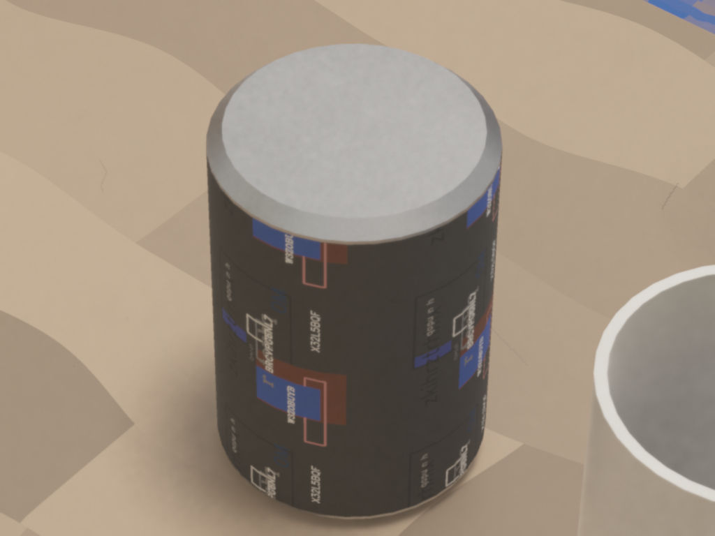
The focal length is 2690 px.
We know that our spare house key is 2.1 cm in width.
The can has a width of 7.2 cm.
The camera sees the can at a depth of 65.3 cm.
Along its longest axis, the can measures 12.6 cm.
